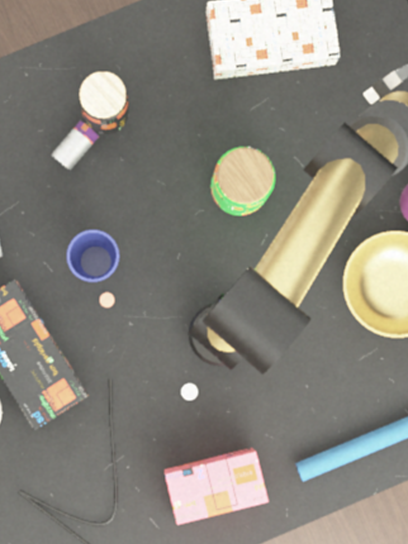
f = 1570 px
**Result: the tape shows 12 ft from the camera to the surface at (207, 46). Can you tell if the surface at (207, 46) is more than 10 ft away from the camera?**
yep

